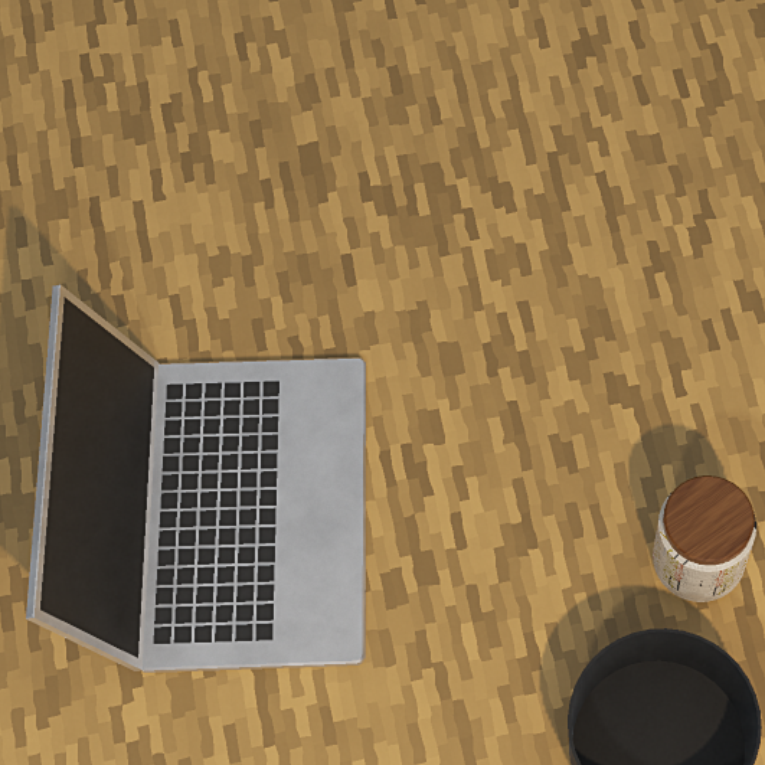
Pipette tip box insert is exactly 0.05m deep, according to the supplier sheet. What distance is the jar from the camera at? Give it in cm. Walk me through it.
Real size: about 8.4 cm
Endpoints: (659, 523), (748, 553)
Size in pixels = sqrt((748 - 659)^2 + (553 - 523)^2) = 94 px
Focal length: about 1890 px
Depth = focal length * real size / size in pixels = 1890 * 8.4 / 94 = 168.9 cm
